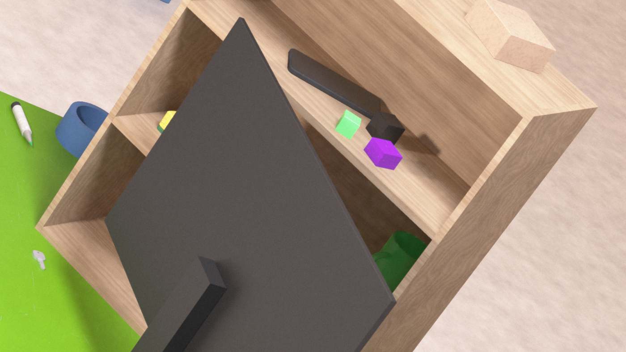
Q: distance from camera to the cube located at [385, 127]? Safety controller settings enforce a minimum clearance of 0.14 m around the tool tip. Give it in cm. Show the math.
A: Actual size ≈ 4.5 cm
Edges: (372, 118), (399, 137)
Size in the image = √((399 - 372)² + (137 - 118)²) = 33 px
Focal length ≈ 2300 px
Distance = focal length × actual size / size in the image = 2300 × 4.5 / 33 = 313.6 cm
